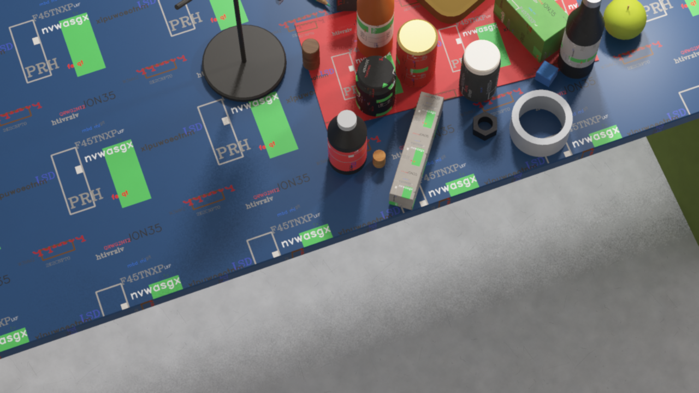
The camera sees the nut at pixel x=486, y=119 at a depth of 2.73 m.
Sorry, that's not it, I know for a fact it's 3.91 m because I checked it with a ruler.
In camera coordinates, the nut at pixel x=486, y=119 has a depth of 3.91 m.
